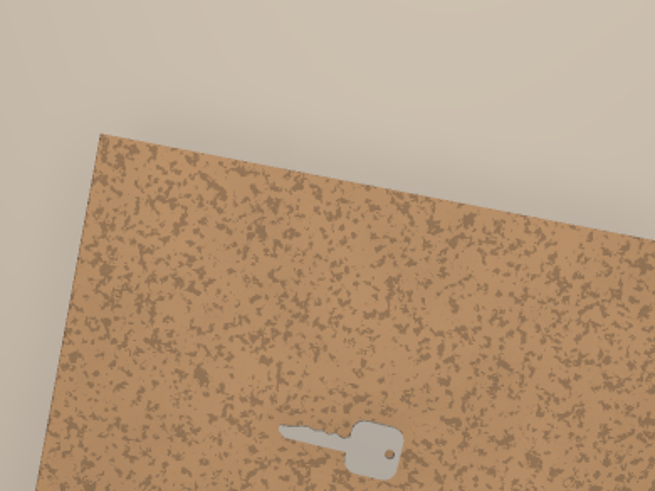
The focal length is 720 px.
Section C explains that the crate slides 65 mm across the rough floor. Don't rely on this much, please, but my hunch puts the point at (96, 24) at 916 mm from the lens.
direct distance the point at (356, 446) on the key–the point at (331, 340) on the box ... 44 mm
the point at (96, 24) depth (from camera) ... 340 mm
